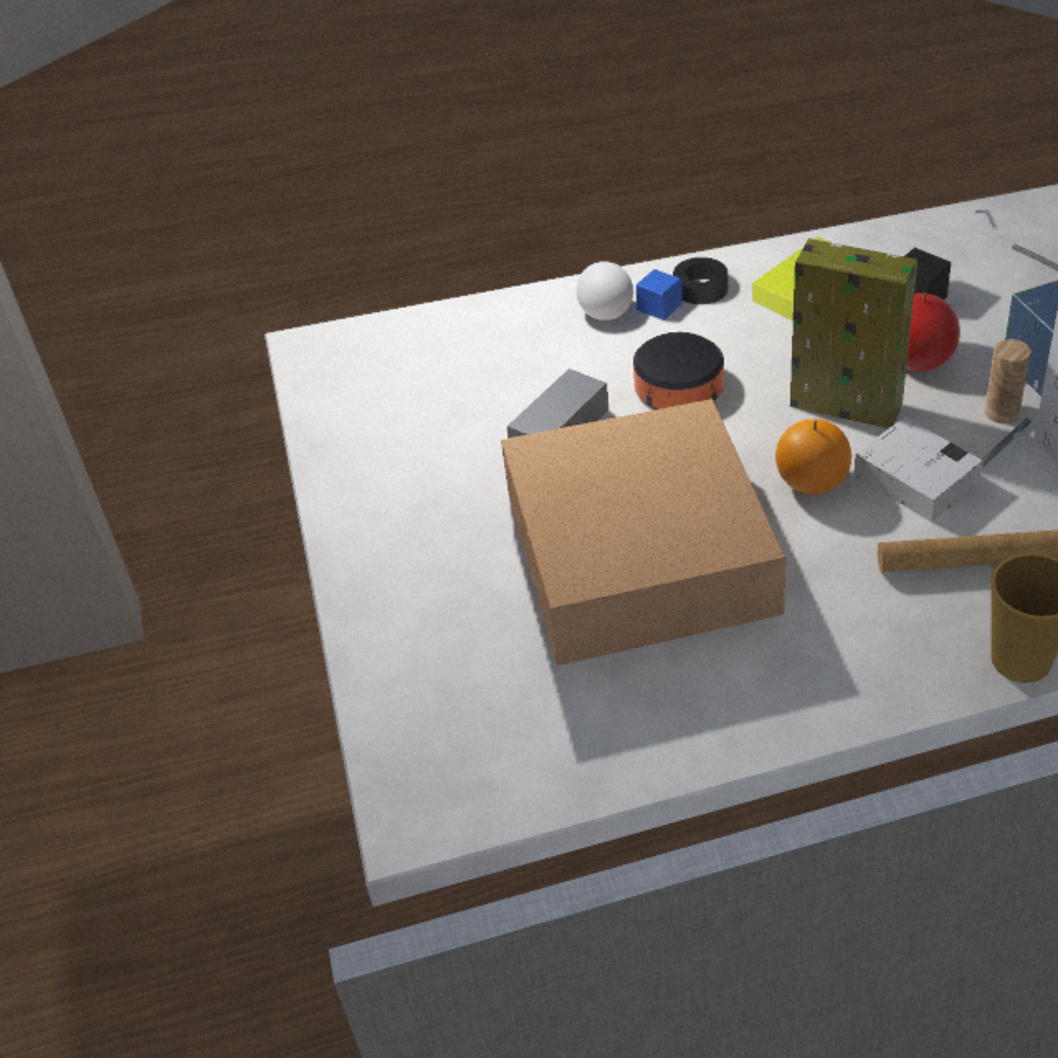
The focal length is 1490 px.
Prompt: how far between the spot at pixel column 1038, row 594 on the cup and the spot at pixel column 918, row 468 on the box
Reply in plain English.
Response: approx 186 mm

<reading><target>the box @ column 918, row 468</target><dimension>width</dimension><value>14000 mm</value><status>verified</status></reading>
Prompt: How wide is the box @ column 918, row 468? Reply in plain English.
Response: 14000 mm can't be right. It looks like about 92 mm.

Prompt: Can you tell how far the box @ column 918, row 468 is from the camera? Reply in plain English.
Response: It's 1284 mm away.

